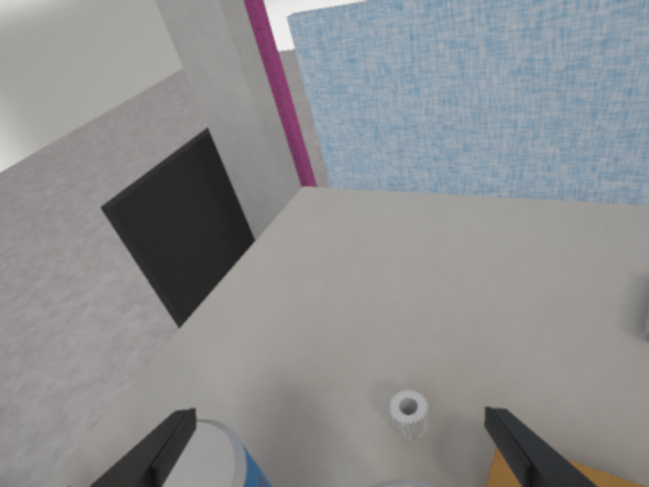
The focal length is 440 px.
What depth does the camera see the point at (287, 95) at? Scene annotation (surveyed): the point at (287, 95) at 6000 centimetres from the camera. Roughly 172.1 centimetres. The 6000 centimetres figure must have the wrong number or unit.
